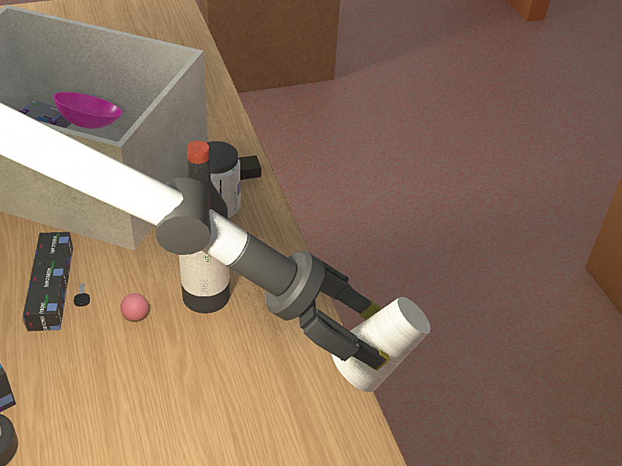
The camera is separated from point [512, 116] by 3.22 m.
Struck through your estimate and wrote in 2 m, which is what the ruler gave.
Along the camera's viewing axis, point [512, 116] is 2 m out.
